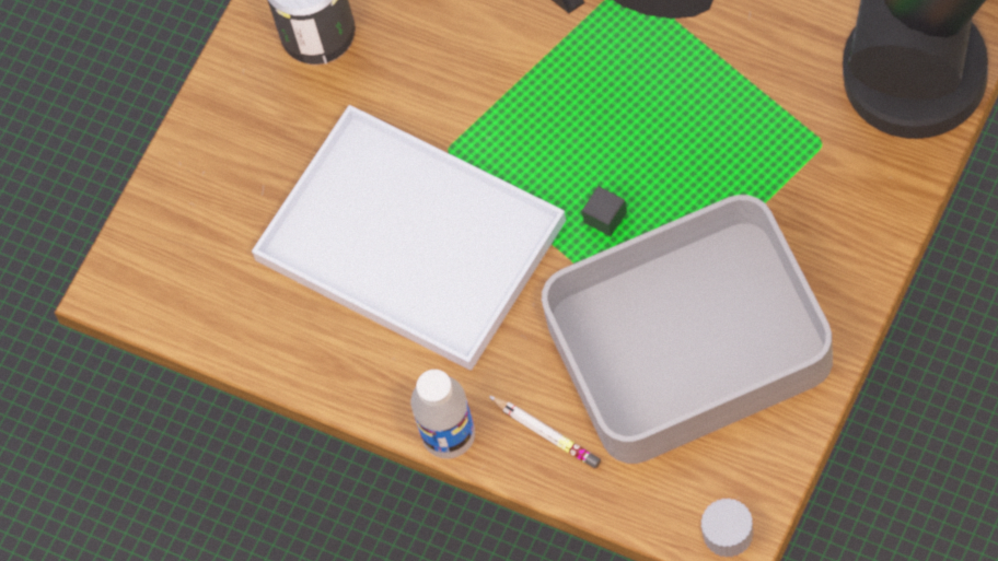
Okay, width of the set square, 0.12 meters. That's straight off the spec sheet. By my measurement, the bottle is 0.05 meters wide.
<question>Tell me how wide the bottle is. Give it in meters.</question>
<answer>0.05 meters</answer>
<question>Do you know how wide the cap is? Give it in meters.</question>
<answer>0.05 meters</answer>
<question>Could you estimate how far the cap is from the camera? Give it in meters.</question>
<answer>3.71 meters</answer>
